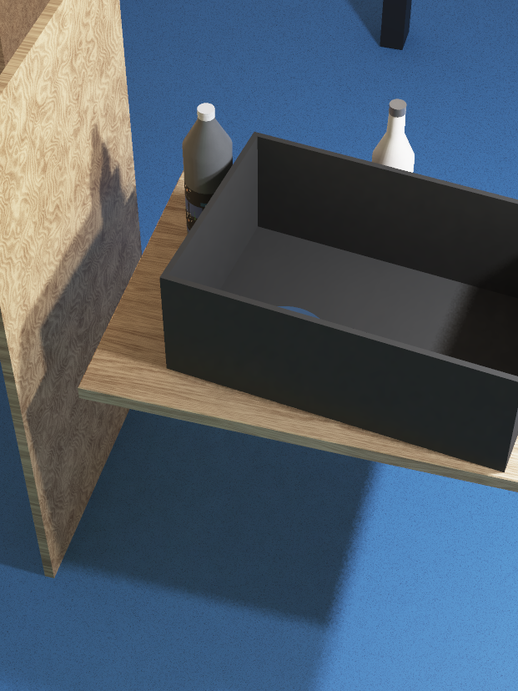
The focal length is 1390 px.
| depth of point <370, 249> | 2.56m. |
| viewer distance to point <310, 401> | 2.31m. |
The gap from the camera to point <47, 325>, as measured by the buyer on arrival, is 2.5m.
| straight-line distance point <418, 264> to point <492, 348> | 0.23m. |
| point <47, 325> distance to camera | 2.5m. |
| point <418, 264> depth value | 2.55m. |
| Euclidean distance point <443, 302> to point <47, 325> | 0.71m. |
